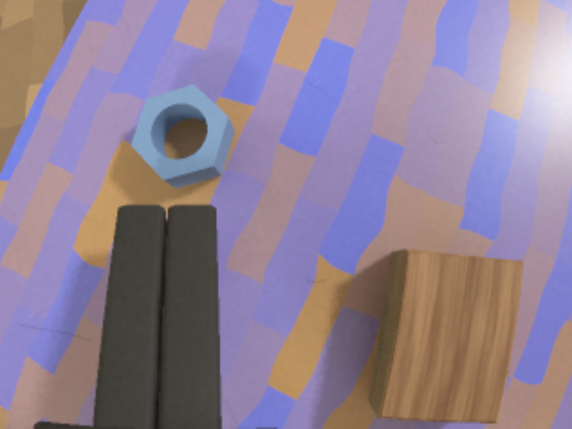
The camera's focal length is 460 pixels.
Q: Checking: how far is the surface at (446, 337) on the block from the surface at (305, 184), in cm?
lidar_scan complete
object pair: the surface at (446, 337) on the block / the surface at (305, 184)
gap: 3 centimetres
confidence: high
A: 3
